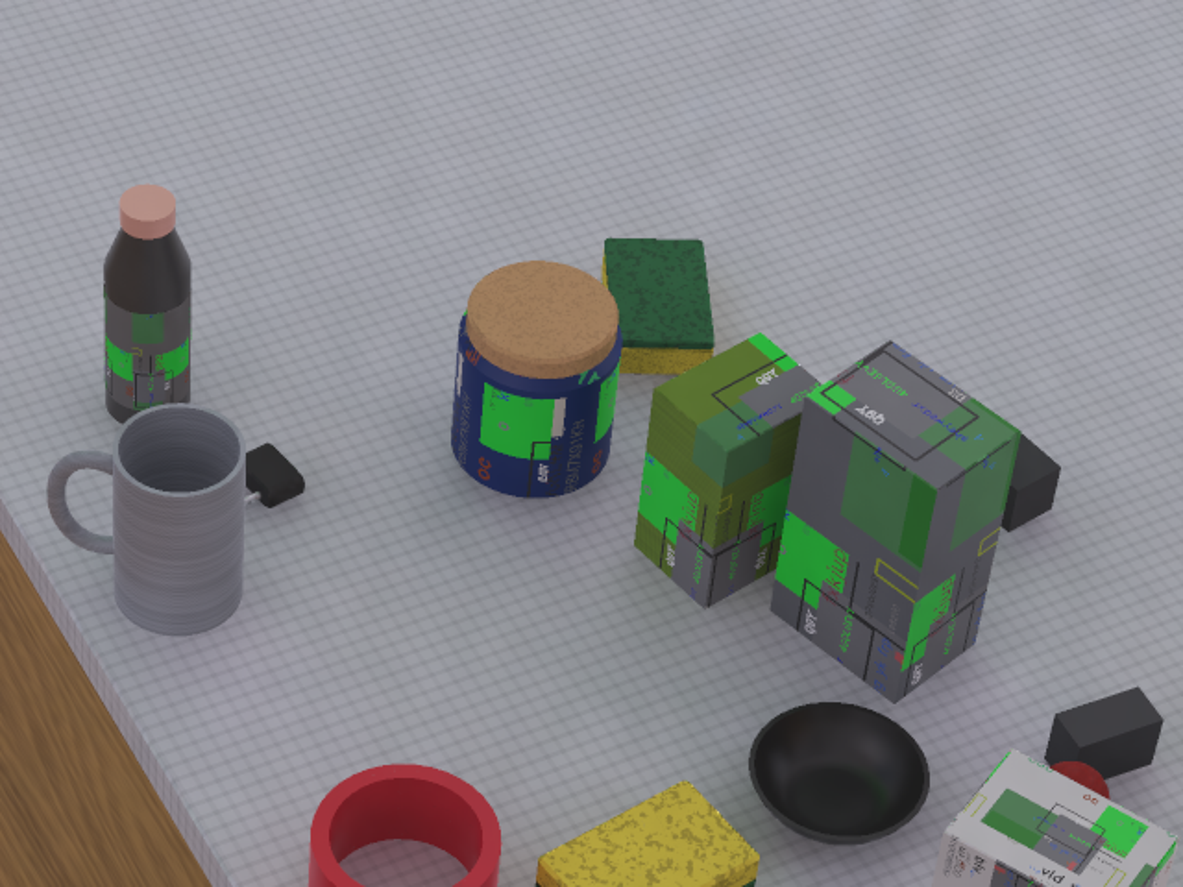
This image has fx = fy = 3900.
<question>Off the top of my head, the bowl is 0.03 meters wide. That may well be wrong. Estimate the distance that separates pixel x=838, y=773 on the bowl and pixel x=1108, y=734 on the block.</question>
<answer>0.14 meters.</answer>
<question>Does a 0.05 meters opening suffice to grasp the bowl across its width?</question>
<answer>No.</answer>
